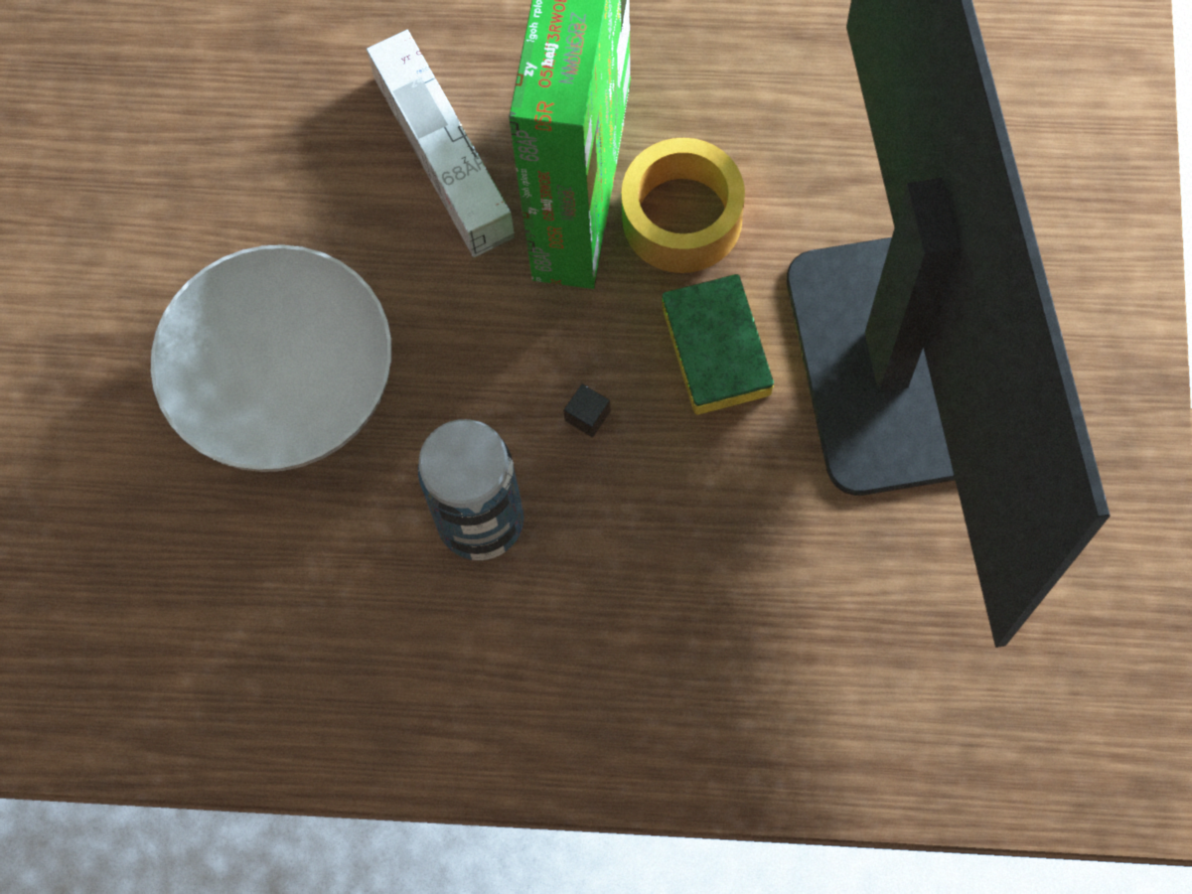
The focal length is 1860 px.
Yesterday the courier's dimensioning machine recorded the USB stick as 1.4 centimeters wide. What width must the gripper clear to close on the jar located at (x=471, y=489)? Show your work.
Depth ≈ 138.5 cm
Opposite edges: (426, 501), (516, 478)
Span in the image = sqrt((516 - 426)^2 + (501 - 478)^2) = 93 px
True span = depth * span in the image / focal length = 138.5 * 93 / 1860 = 6.9 cm
